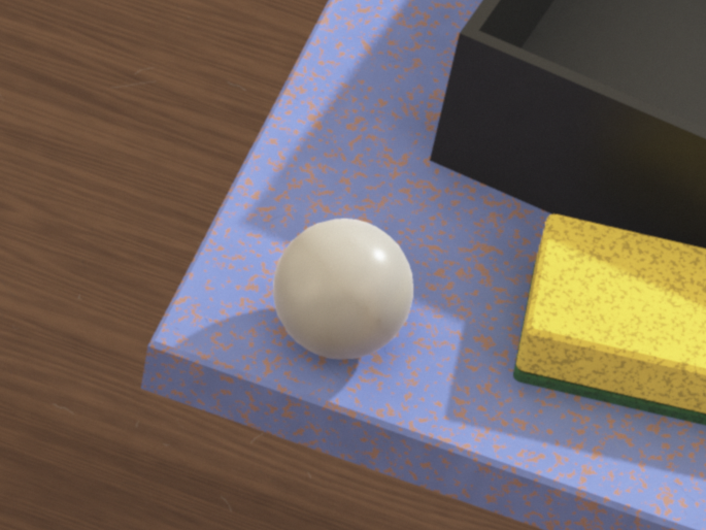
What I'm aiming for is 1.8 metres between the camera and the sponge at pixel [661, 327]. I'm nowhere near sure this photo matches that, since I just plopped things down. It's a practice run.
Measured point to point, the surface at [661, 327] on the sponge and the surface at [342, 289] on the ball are 0.14 metres apart.
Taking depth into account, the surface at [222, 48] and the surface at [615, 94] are 1.28 metres apart.
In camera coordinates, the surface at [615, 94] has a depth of 1.45 metres.
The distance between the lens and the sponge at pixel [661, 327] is 1.43 metres.
